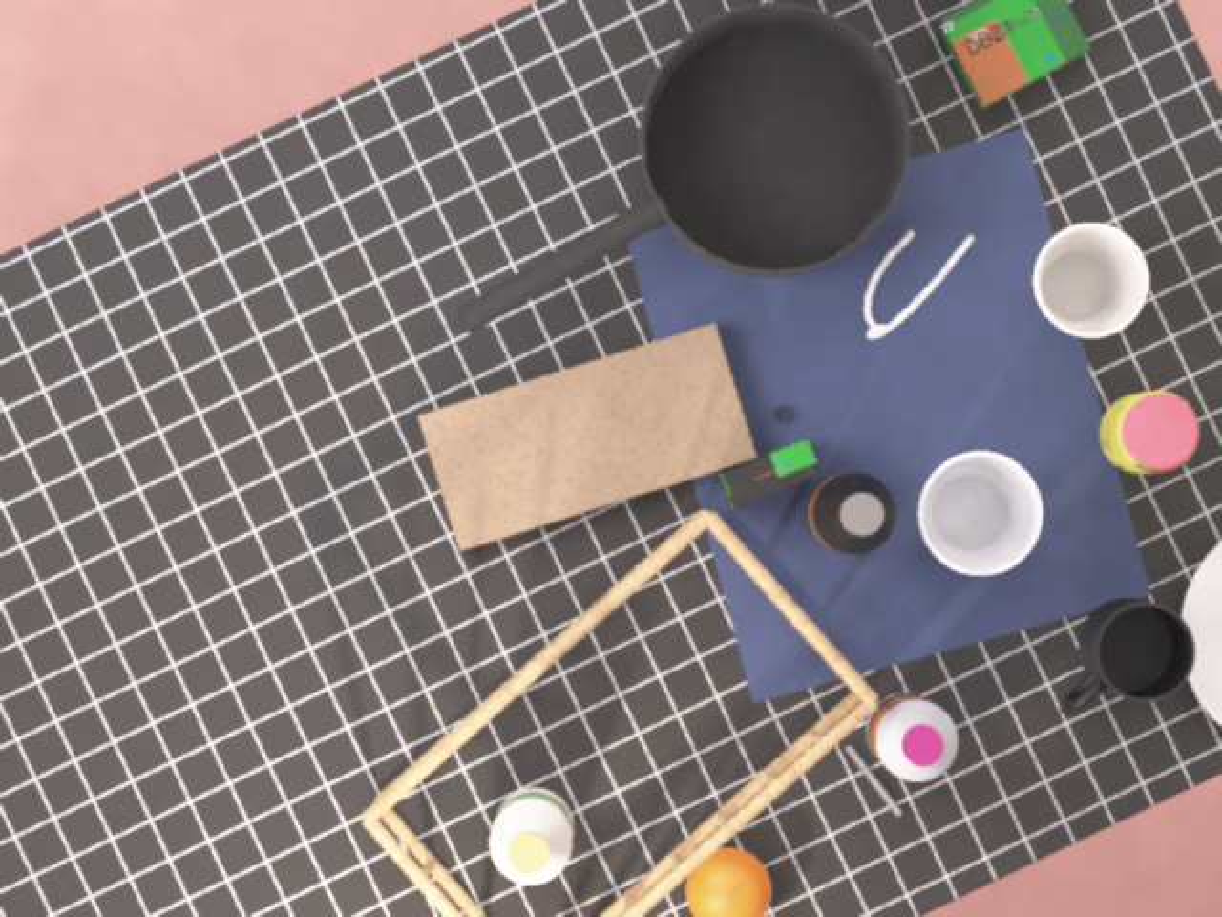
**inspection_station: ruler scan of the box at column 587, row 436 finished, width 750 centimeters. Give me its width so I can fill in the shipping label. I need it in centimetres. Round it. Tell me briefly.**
That 750 centimeters doesn't fit this picture. I'd estimate 11 centimeters.

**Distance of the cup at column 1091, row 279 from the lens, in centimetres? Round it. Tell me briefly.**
The cup at column 1091, row 279 sits about 322 centimeters away.

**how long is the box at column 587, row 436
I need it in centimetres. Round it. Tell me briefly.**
Somewhere around 23 centimeters.

